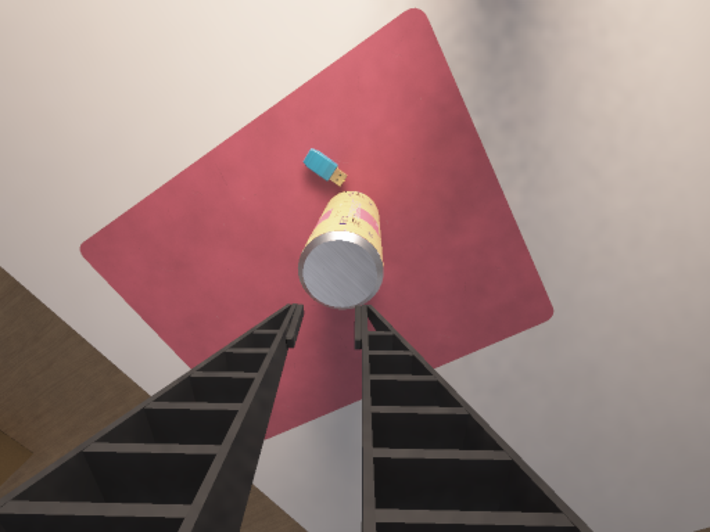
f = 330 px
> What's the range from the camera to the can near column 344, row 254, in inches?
7.7in
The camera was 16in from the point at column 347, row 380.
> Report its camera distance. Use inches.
16in
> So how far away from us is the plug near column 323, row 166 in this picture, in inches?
11.7in
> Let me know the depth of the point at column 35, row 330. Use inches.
51.9in
